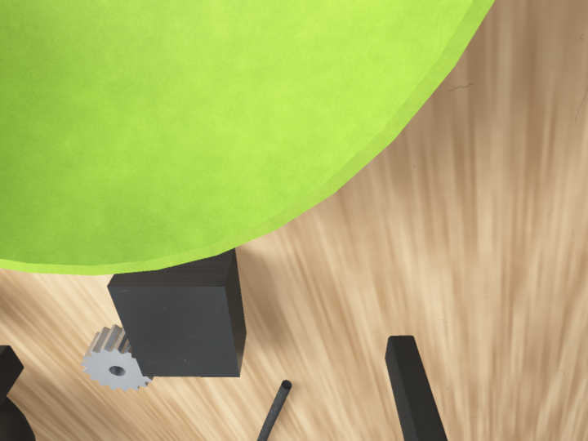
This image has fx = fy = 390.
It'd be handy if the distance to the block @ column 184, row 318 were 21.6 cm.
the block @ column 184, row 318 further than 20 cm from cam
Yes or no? No.
